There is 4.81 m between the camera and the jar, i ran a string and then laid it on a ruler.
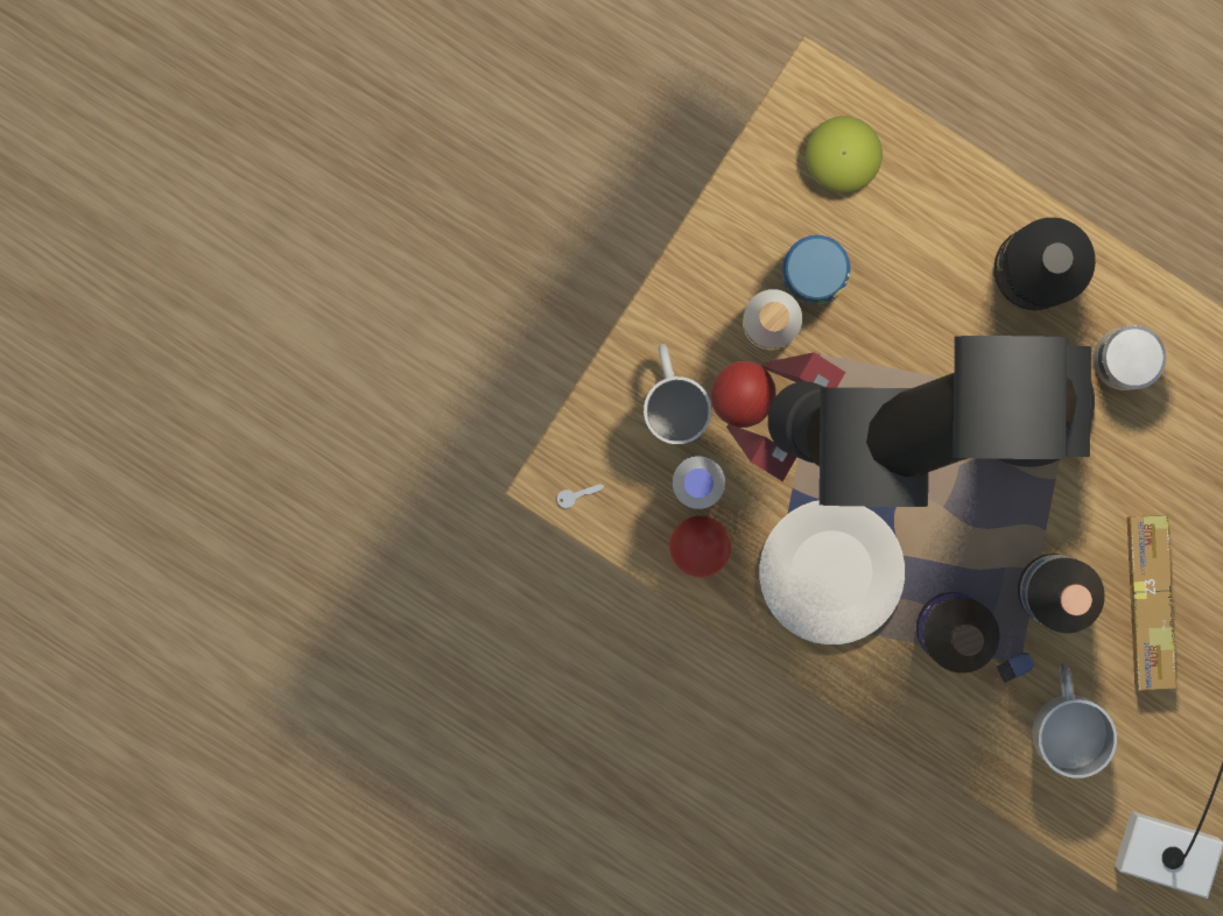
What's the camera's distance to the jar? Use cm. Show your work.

Depth: about 481.0 cm (your figure)
No estimate is needed, so the answer is 481.0 cm.
